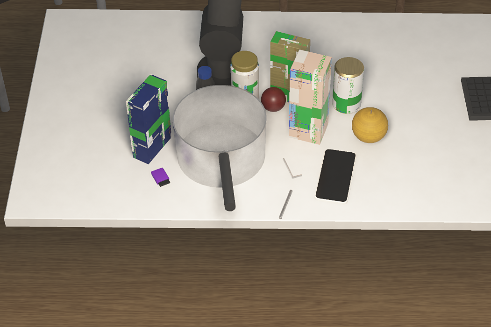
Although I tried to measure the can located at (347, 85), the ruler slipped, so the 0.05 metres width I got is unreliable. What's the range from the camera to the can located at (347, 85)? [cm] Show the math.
Real size ≈ 6.4 cm
Edge pixels: (333, 84), (362, 86)
Size in the image = √((362 − 333)² + (86 − 84)²) = 29 px
Focal length ≈ 1200 px
Depth = focal length × real size ÷ size in the image = 1200 × 6.4 ÷ 29 = 264.8 cm
